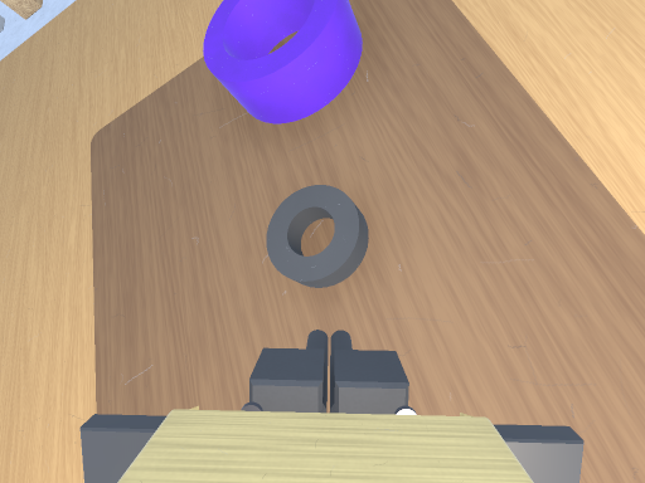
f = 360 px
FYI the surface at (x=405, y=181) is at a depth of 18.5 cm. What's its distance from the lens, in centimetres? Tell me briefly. The depth is 18.5 cm.
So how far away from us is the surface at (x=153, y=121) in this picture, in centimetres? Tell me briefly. Depth: 29 cm.
